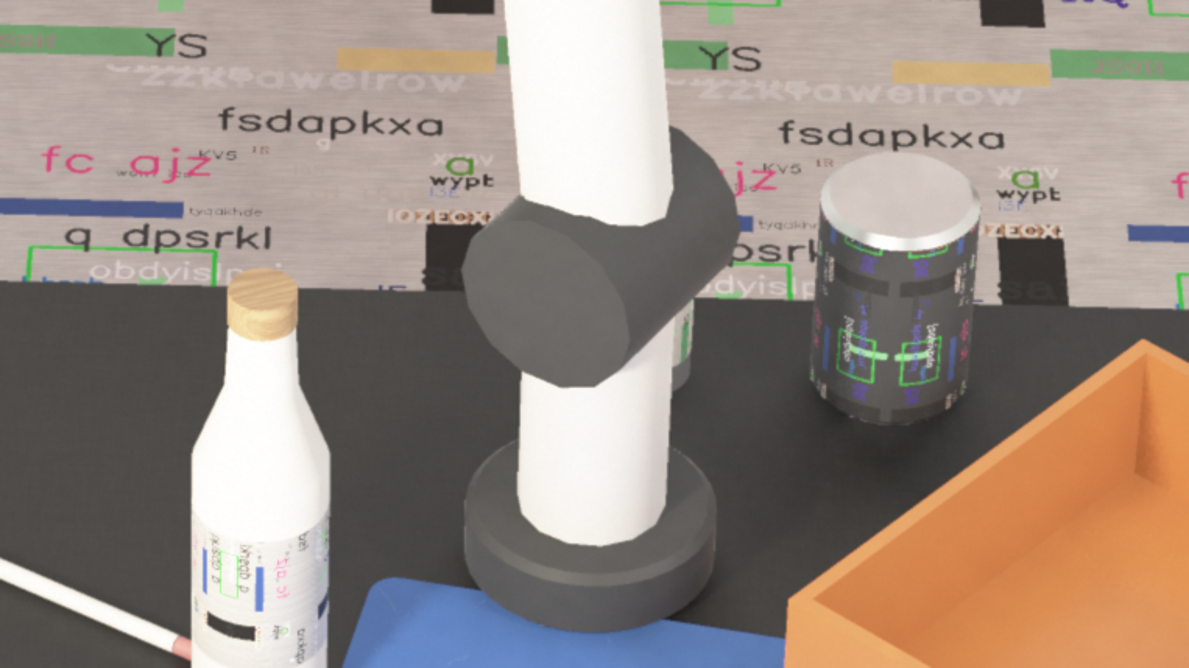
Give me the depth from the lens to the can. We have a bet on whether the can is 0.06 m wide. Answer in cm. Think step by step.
Actual size ~ 7.3 cm
Edge pixels: (816, 283), (973, 293)
Size in pixels = sqrt((973 - 816)**2 + (293 - 283)**2) = 157 px
Focal length ~ 7890 px
Depth = focal length * actual size / size in pixels = 7890 * 7.3 / 157 = 366.9 cm
